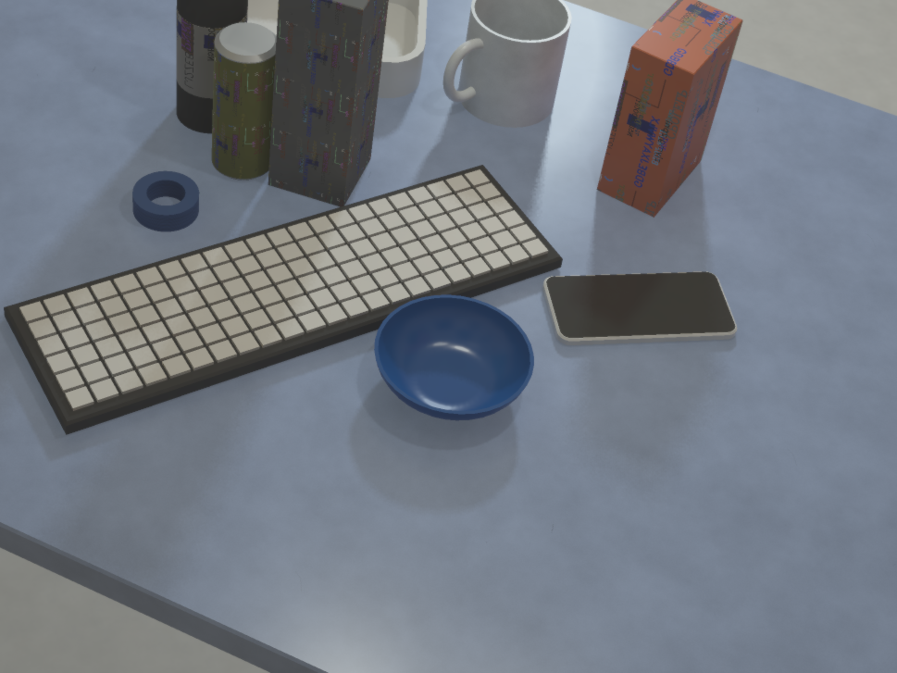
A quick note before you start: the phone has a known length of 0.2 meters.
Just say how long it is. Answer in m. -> 0.2 meters
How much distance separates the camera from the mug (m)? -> 1.9 meters
